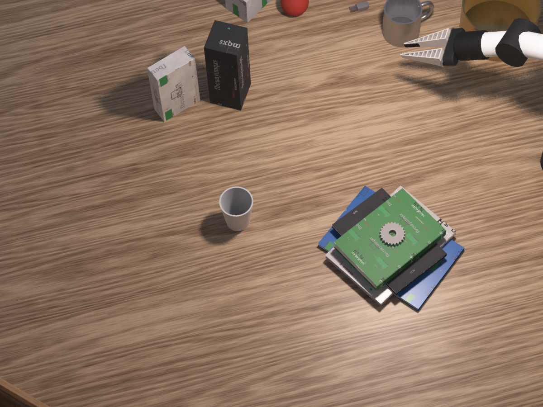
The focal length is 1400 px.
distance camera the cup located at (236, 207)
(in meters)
~2.9 m
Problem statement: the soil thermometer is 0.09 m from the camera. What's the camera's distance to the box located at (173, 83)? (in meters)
~2.92 m
